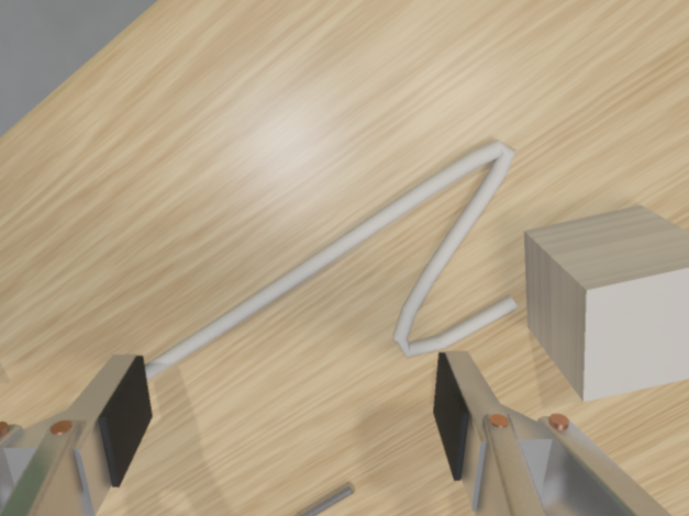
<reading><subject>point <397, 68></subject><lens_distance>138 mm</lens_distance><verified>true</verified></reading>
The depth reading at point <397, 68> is 138 mm.
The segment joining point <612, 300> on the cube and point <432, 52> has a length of 81 mm.
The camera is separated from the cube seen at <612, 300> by 132 mm.
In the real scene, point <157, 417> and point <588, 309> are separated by 147 mm, point to point.
